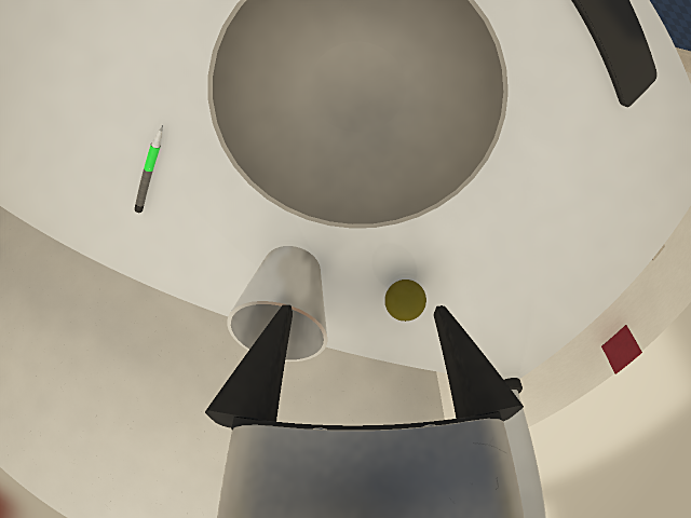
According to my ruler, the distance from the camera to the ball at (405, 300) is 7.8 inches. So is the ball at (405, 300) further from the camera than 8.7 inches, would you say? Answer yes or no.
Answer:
no
